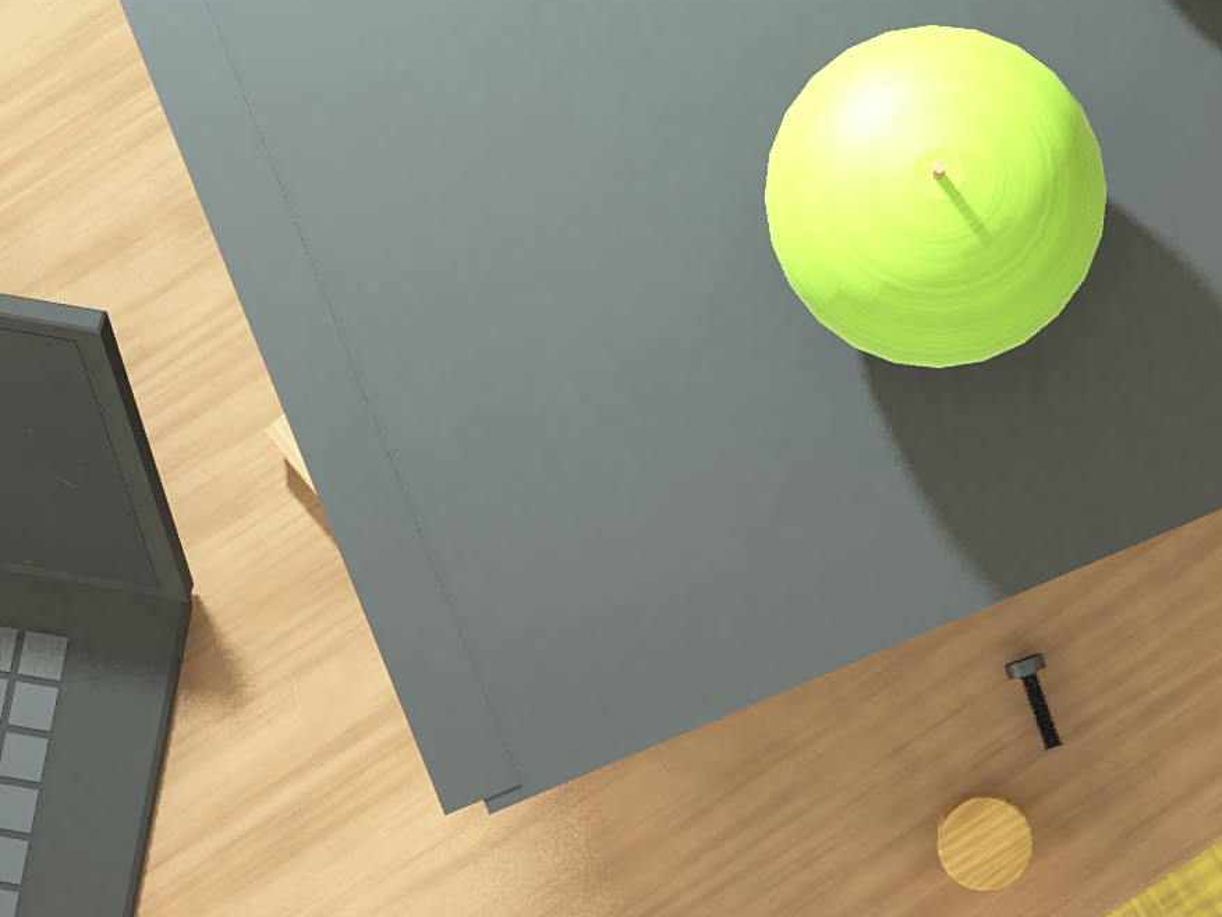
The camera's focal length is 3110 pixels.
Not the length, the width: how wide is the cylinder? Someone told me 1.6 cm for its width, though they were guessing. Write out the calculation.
Distance from the camera ≈ 113.8 cm
Edge pixels: (937, 841), (1031, 841)
Apparent size = 1031 − 937 = 94 px
Real size = distance from the camera × apparent size ÷ focal length = 113.8 × 94 ÷ 3110 = 3.4 cm
